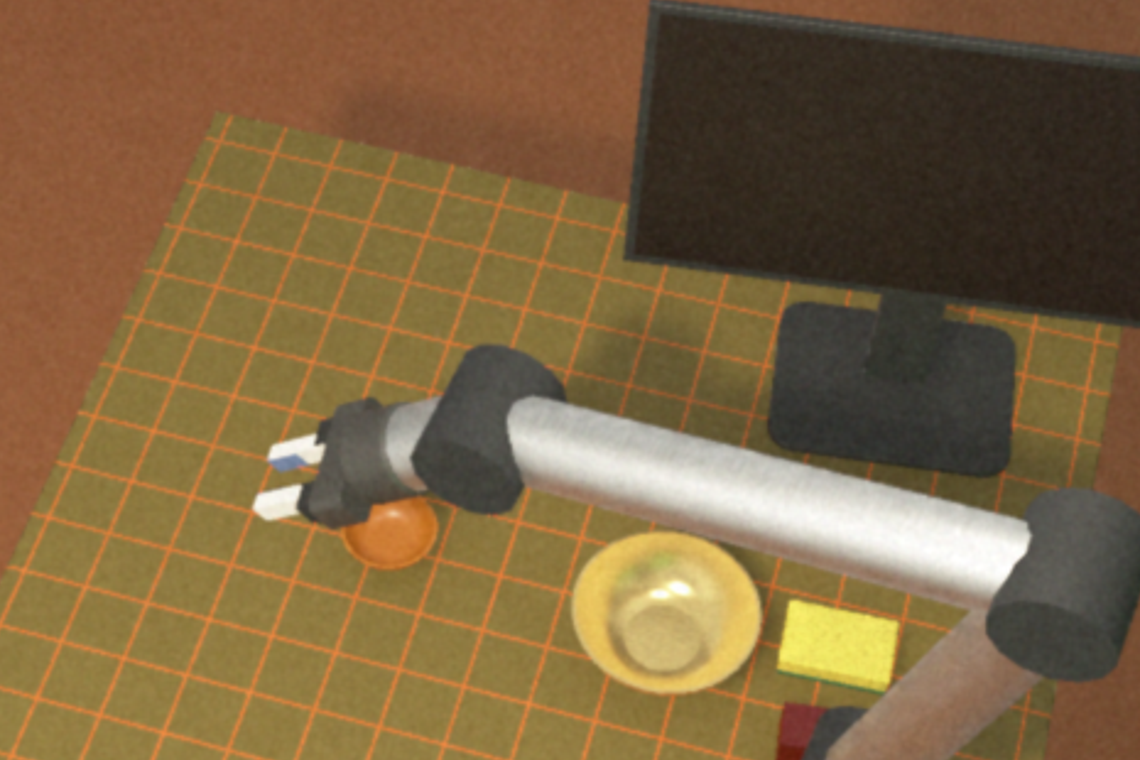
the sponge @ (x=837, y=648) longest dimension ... 0.09 metres
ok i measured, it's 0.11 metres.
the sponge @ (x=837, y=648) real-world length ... 0.11 metres
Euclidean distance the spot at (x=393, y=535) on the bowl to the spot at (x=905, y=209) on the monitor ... 0.62 metres
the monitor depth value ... 2.43 metres
